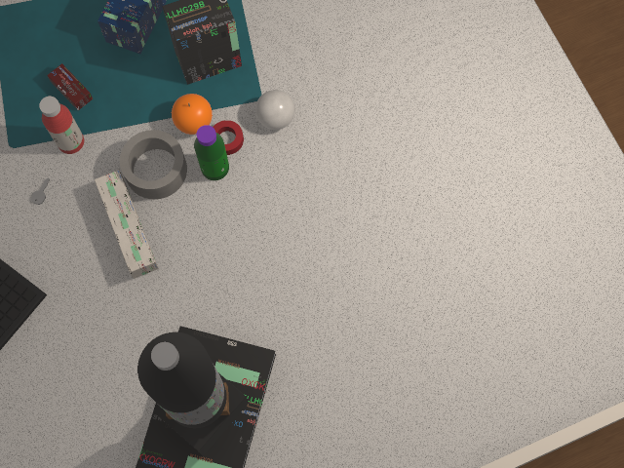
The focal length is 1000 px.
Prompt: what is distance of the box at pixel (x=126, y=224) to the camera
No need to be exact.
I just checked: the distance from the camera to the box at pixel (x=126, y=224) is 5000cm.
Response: 5000cm can't be right. It looks like about 162cm.

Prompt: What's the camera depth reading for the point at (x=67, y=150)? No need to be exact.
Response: 168cm

